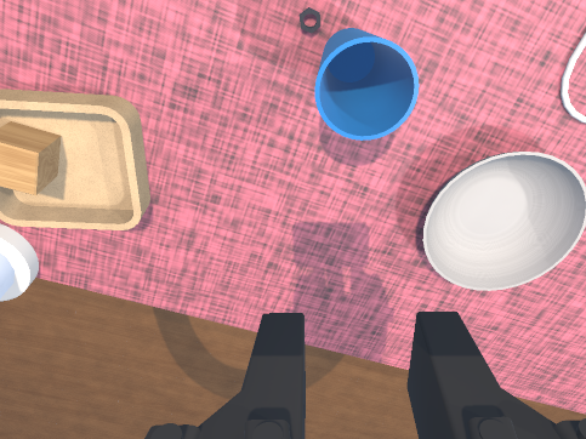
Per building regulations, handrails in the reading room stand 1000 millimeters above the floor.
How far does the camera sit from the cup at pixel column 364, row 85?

354 millimeters

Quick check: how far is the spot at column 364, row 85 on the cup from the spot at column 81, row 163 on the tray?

262 millimeters

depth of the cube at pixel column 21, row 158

365 millimeters

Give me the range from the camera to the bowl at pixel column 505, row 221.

439 millimeters

